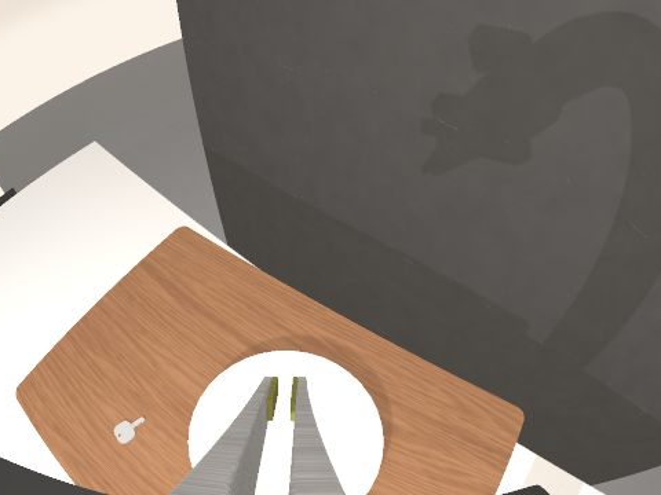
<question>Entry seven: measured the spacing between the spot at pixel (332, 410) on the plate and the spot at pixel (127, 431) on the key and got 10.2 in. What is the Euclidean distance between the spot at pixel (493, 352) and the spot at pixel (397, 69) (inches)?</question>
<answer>27.6</answer>
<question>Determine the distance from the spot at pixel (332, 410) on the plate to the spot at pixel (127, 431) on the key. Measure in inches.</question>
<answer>10.2</answer>
